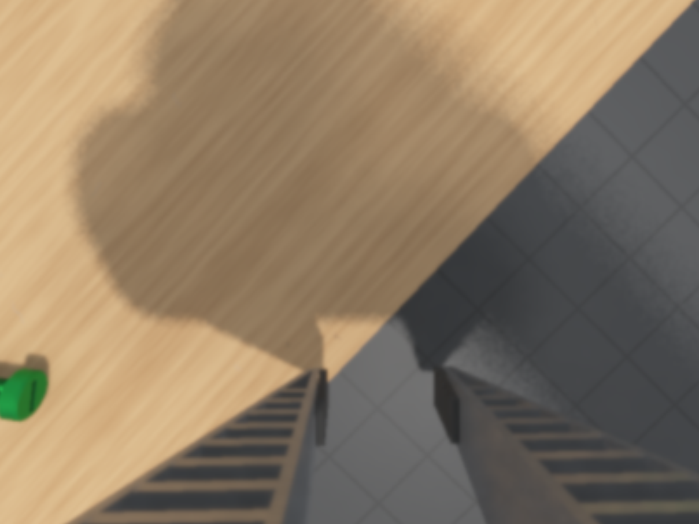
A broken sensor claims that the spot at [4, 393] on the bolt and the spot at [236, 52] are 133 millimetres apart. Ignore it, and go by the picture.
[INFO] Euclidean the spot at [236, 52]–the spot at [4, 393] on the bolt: 126 millimetres
